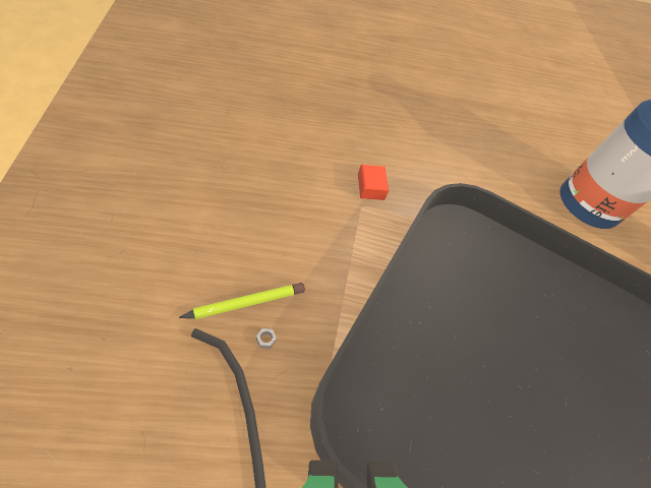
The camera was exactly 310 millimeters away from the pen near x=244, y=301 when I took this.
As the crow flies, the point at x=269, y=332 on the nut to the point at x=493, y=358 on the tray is 176 millimeters.
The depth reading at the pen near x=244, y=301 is 310 millimeters.
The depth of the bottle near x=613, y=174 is 384 millimeters.
